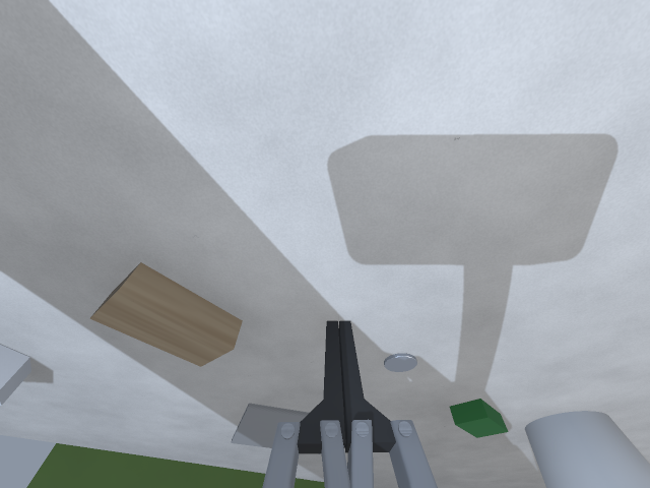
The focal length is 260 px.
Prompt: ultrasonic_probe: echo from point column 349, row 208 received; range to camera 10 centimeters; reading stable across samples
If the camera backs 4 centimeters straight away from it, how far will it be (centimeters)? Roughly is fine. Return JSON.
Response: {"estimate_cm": 14}

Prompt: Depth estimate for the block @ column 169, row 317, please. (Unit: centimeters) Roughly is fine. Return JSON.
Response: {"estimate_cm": 12}

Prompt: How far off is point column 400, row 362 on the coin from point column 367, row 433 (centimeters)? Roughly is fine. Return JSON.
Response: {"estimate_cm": 7}

